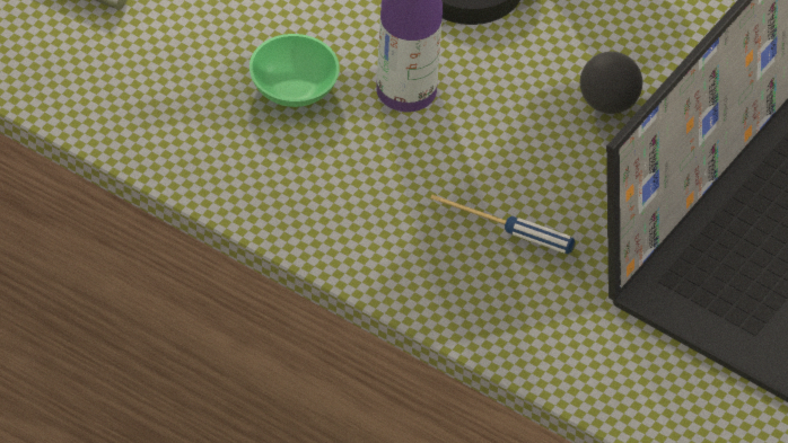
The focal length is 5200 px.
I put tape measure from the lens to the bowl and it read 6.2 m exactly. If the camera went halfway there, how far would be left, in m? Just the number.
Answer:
3.1
